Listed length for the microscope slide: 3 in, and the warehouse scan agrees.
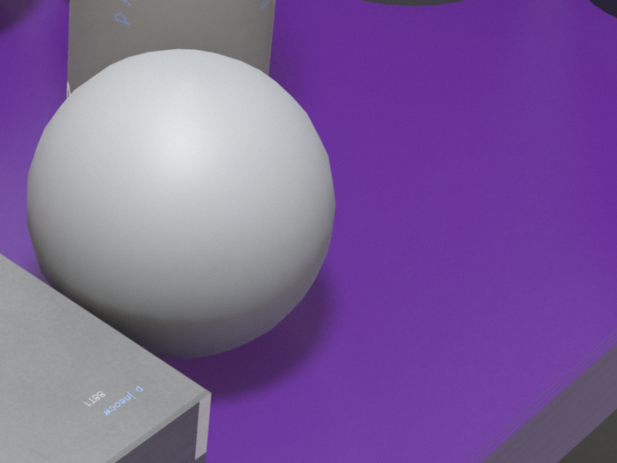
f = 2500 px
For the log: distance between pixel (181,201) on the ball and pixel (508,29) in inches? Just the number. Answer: 7.1
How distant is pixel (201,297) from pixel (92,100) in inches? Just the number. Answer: 1.9
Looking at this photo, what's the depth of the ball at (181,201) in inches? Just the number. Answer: 20
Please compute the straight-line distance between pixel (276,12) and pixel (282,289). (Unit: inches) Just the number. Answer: 6
